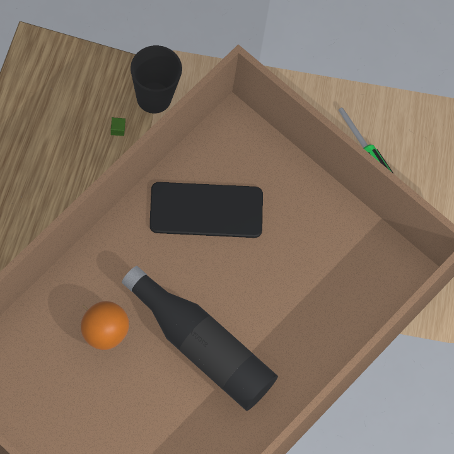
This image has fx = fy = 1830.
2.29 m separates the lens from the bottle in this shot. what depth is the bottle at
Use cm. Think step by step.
Depth = 229.0 cm, as given
No estimate is needed, so the answer is 229.0 cm.
